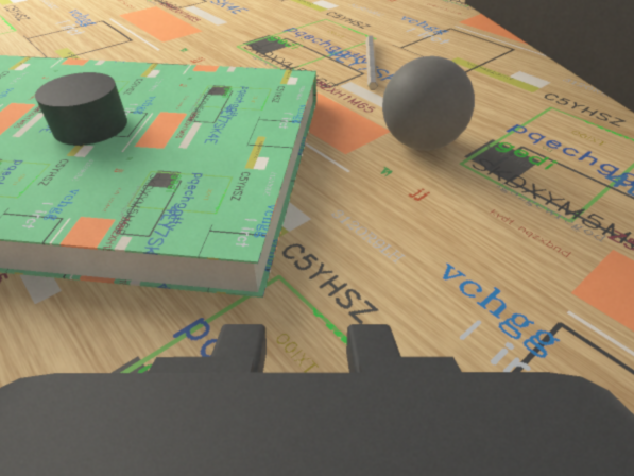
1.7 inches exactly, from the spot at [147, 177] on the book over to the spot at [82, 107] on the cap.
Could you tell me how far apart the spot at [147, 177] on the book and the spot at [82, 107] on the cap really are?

1.7 inches

